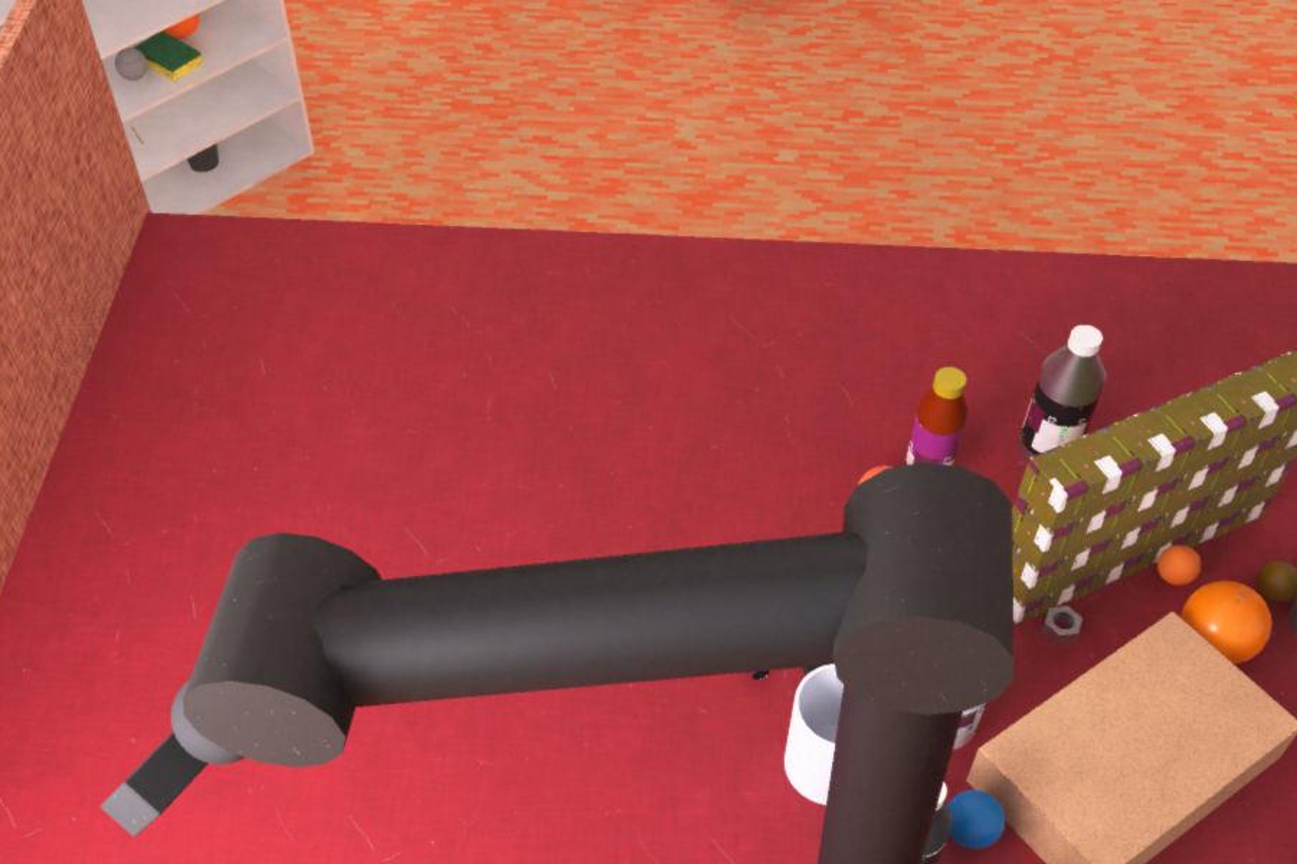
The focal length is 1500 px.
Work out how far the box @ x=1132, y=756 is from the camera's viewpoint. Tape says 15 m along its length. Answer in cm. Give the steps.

15 m can't be right, so I'll go by the picture.
Real size ≈ 25.5 cm
Opposite edges: (1021, 837), (1236, 668)
Size in pixels = √((1236 - 1021)² + (837 - 668)²) = 273 px
Distance from the camera = focal length × real size / size in pixels = 1500 × 25.5 / 273 = 140.1 cm
